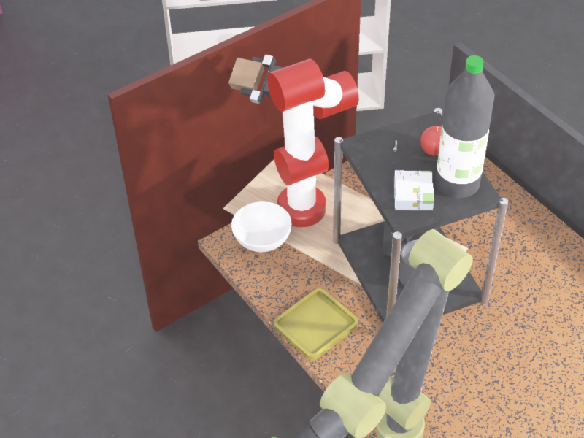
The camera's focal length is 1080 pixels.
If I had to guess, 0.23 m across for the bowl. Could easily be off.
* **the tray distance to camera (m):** 2.31
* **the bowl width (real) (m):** 0.13
